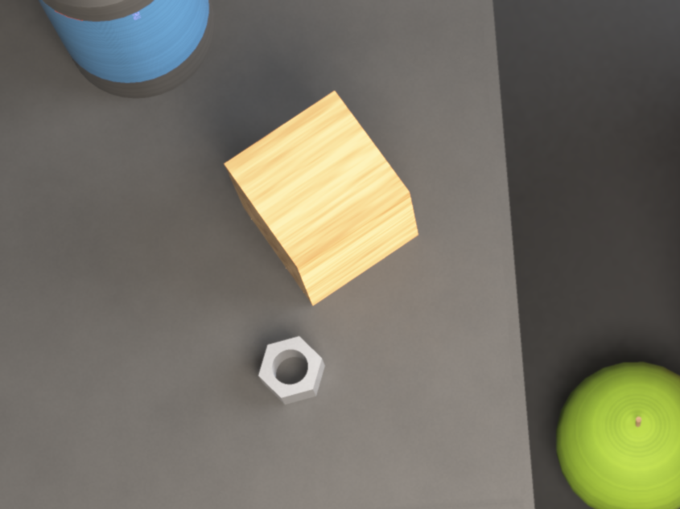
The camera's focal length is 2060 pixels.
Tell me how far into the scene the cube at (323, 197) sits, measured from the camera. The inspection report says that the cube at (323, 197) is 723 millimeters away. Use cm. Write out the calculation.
Depth = 72.3 cm, as given
There's nothing to calculate: the depth is 72.3 cm.
